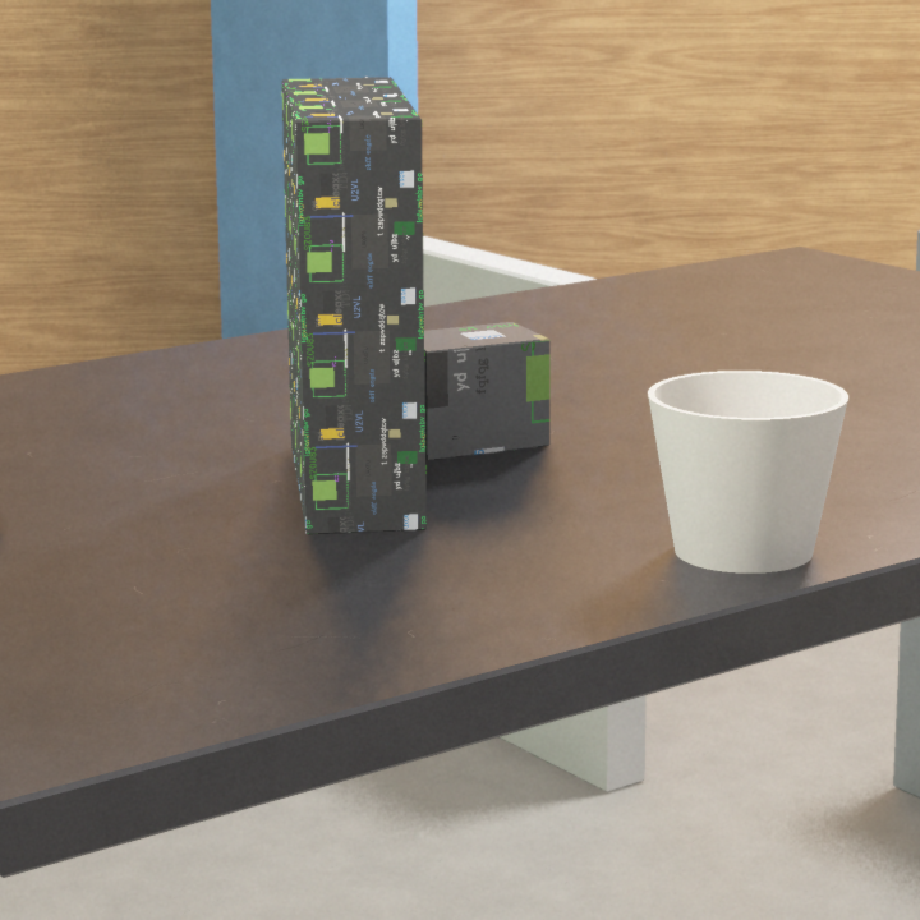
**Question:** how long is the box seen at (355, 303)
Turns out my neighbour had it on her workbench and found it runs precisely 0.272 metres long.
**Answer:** 0.272 metres

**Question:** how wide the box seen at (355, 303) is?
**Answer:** 0.079 metres

